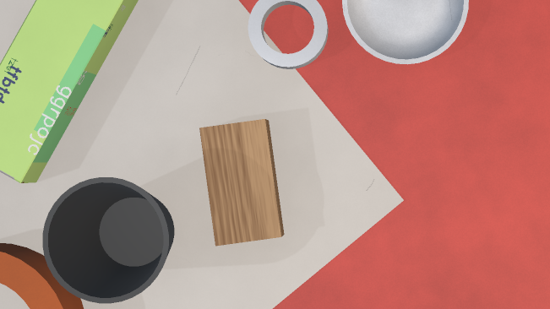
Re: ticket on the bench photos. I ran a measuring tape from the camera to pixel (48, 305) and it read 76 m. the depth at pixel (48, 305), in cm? 76 m can't be right. It looks like about 76.4cm.
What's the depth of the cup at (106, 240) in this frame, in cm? 80.7cm
